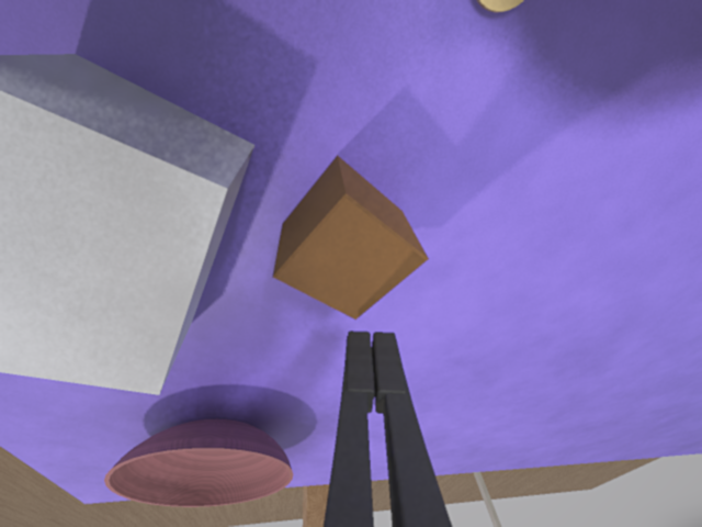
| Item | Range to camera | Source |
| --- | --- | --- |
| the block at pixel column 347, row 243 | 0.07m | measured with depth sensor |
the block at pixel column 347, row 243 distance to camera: 0.07m
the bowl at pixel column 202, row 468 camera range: 0.21m
